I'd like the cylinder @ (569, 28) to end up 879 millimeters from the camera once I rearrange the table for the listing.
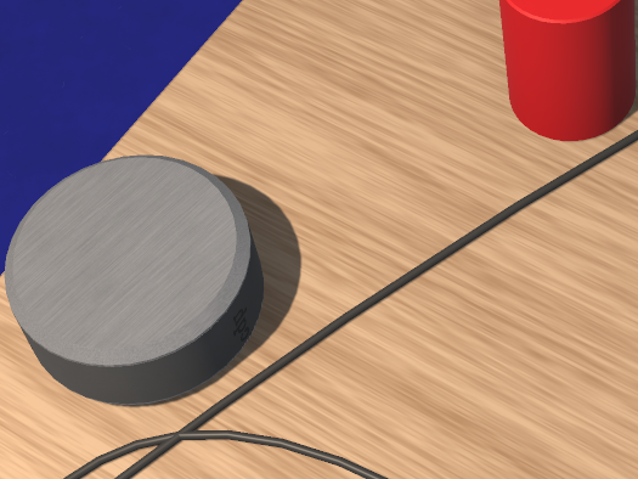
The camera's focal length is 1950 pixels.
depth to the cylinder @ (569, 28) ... 648 millimeters
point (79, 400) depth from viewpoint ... 670 millimeters
